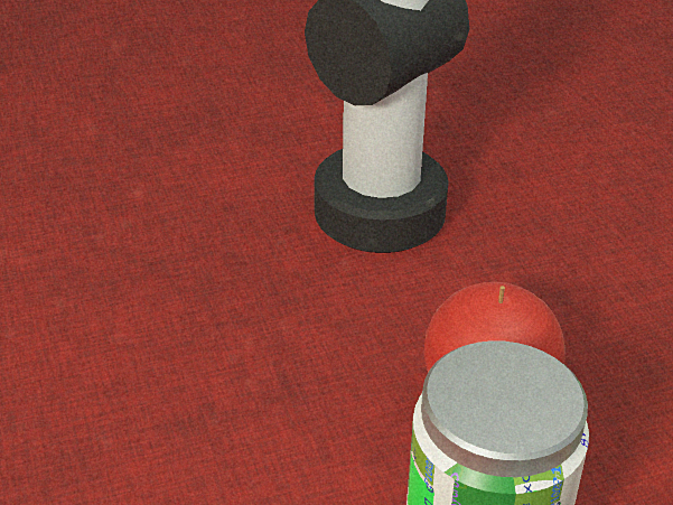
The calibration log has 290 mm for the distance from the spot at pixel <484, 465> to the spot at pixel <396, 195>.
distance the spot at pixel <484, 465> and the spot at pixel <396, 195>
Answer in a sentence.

Measured in 3D, the distance from the spot at pixel <484, 465> to the spot at pixel <396, 195> is 290 mm.

